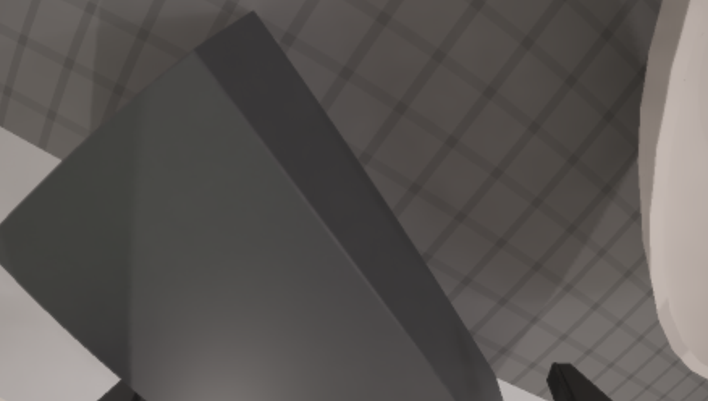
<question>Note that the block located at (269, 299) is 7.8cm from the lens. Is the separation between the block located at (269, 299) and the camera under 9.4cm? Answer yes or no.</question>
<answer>Yes.</answer>
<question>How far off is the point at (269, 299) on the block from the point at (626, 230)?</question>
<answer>About 11.2cm.</answer>
